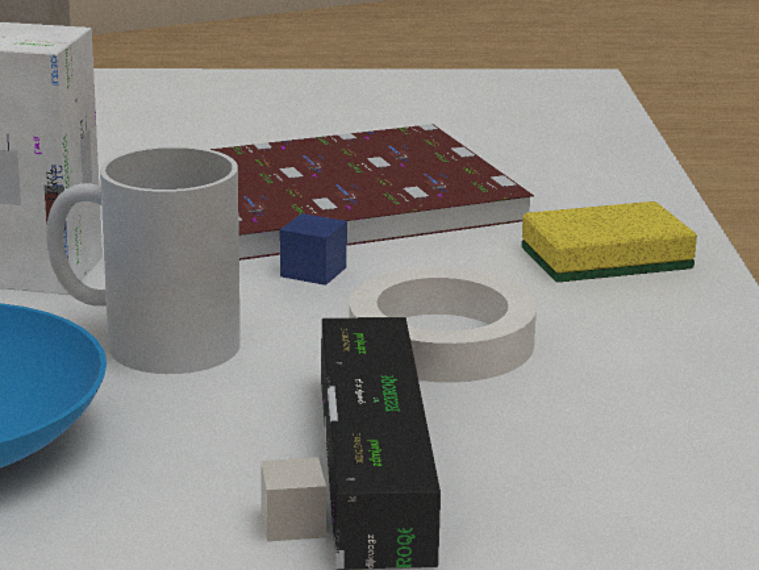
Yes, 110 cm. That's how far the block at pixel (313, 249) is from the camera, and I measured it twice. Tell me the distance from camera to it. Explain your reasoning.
Depth ≈ 110.0 cm (from the question)
No estimate is needed, so the answer is 110.0 cm.
